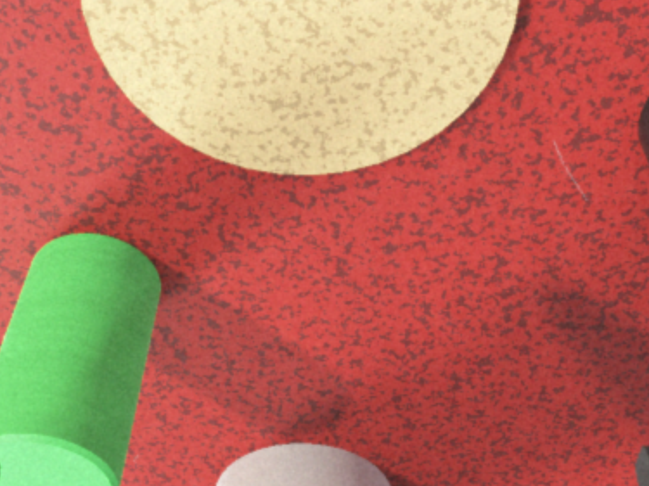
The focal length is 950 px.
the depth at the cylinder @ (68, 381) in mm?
210
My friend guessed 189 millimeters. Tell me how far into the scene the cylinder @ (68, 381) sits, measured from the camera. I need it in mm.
210
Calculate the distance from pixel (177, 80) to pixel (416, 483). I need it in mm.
169
